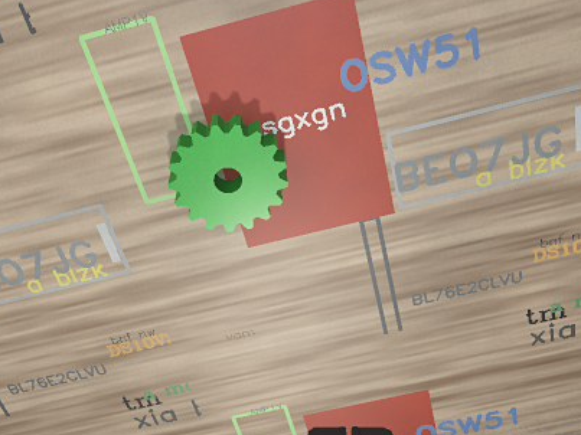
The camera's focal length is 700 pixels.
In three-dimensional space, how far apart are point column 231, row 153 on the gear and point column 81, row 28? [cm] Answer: 6 cm
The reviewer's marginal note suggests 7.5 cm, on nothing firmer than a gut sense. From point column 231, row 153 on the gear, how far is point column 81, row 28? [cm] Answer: 6 cm
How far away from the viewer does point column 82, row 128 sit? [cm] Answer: 23.1 cm
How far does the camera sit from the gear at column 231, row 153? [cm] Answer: 22.8 cm
